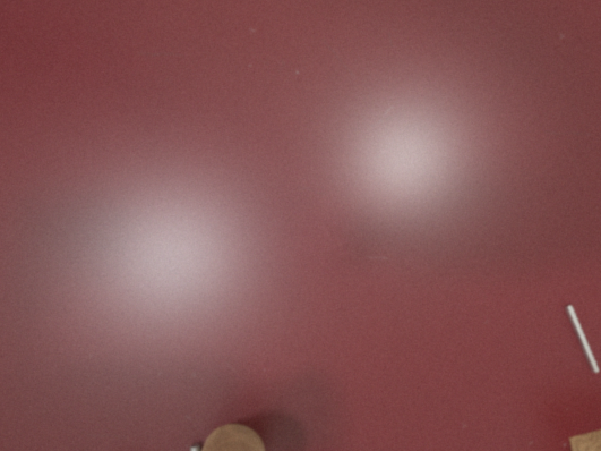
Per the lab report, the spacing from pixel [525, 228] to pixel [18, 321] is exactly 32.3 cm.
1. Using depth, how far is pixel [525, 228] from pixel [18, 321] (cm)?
32.3
